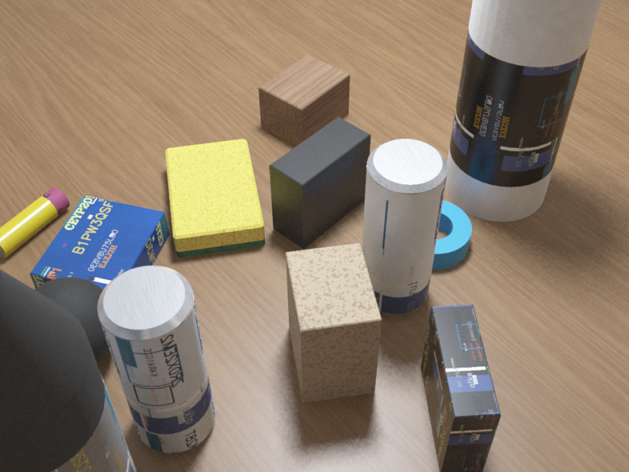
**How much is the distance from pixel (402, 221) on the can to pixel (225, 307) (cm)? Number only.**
16

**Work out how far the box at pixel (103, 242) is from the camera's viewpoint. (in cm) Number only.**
61

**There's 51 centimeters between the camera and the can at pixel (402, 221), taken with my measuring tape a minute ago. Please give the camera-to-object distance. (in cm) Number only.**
51

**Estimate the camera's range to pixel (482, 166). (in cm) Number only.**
62

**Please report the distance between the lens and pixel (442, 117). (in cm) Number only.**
75

